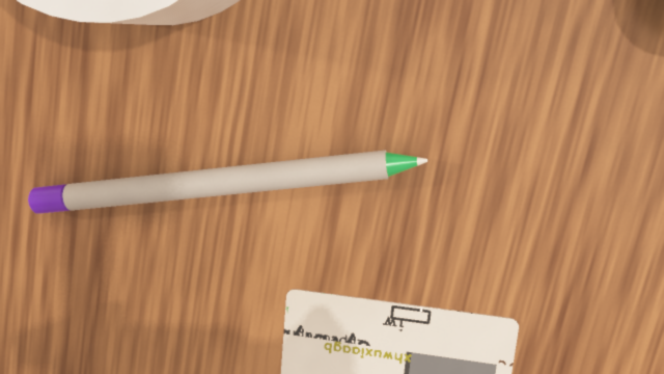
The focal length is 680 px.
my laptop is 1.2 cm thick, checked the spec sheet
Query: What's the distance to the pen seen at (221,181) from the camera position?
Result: 24.1 cm
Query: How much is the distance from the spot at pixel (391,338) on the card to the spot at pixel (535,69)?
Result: 10.9 cm
